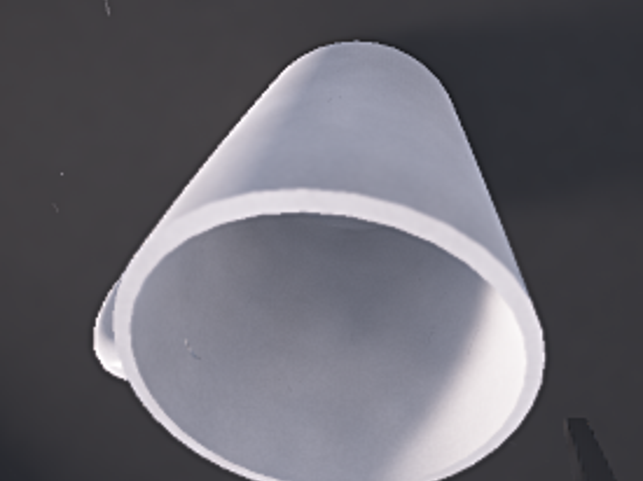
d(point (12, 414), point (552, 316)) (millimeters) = 344
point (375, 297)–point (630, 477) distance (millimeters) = 266
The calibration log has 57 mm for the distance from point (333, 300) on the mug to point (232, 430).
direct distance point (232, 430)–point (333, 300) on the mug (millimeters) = 57
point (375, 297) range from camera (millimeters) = 145
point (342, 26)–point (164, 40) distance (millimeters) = 61
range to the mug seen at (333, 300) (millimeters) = 146
